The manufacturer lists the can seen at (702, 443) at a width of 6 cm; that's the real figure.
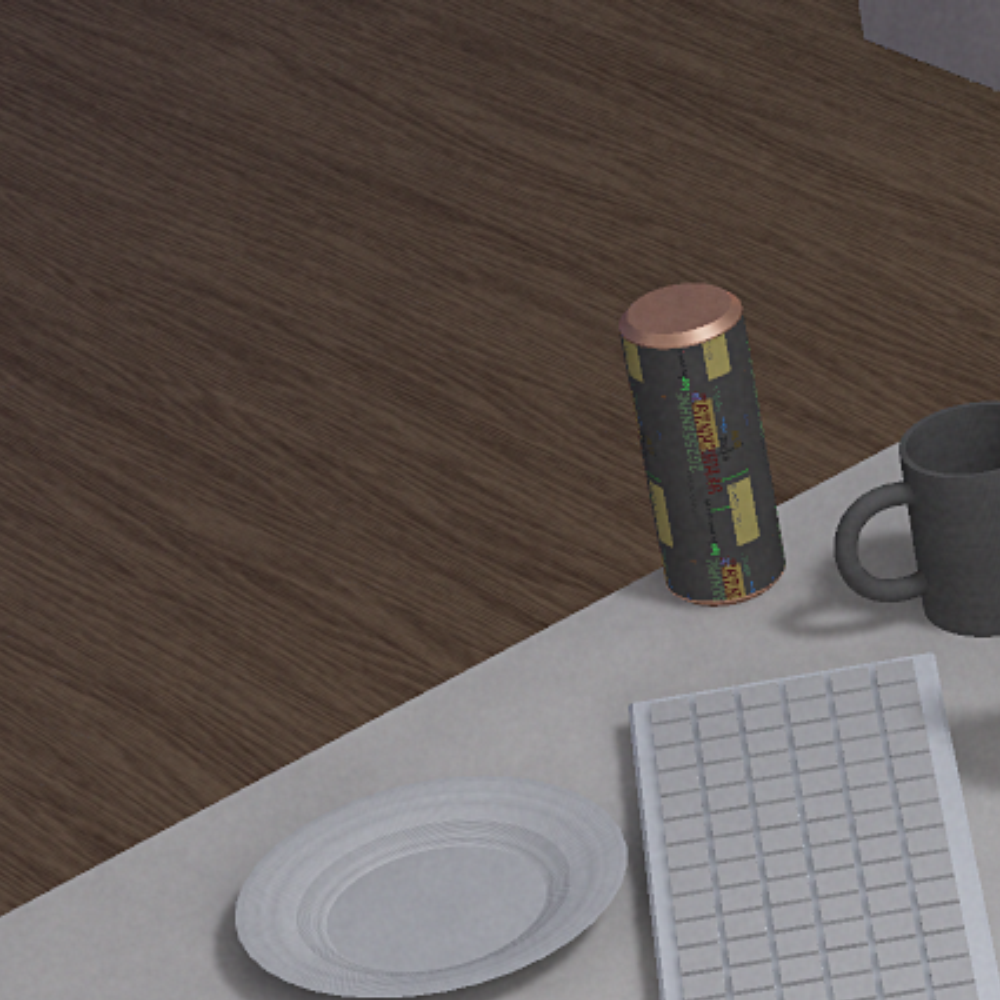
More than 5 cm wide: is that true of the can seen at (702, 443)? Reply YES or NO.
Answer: YES
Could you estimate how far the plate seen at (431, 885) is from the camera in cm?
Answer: 269
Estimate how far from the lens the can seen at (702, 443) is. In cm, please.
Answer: 282
